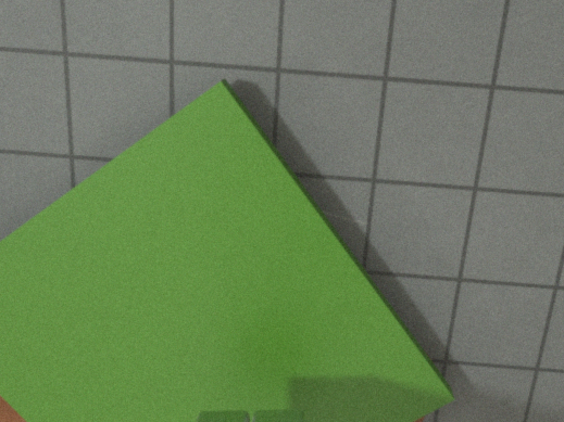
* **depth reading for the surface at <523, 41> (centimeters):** 10.2
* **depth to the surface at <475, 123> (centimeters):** 10.8
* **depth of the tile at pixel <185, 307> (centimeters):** 11.9
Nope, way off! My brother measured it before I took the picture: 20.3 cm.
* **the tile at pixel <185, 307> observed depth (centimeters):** 20.3
